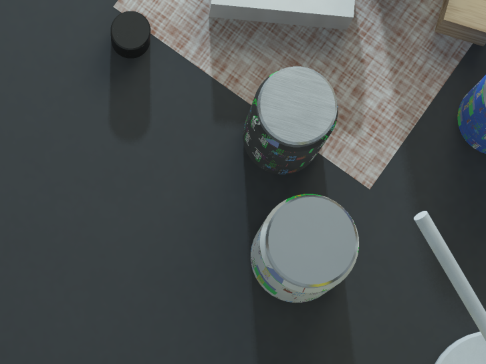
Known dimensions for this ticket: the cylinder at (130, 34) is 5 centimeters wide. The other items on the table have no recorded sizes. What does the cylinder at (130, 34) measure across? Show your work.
Physical span = 5.0 cm (as stated)
No estimate is needed, so the answer is 5.0 cm.
